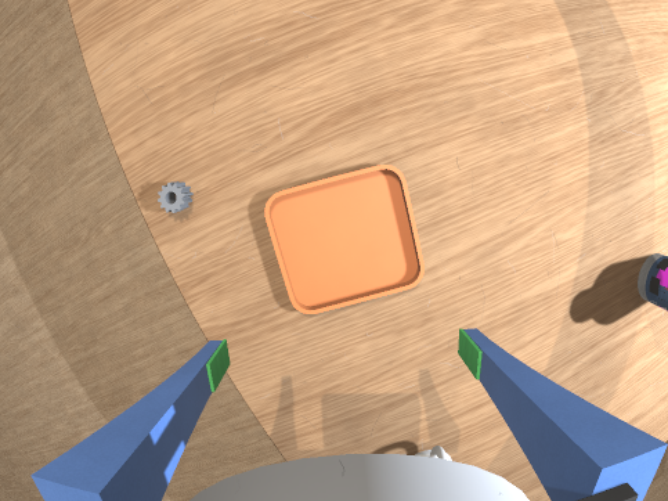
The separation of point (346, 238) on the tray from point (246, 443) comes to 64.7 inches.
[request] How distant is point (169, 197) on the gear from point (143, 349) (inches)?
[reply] Straight line: 56.5 inches.
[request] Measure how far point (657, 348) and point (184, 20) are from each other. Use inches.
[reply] It comes to 39 inches.
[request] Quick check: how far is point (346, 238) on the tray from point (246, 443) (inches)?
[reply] Straight line: 64.7 inches.
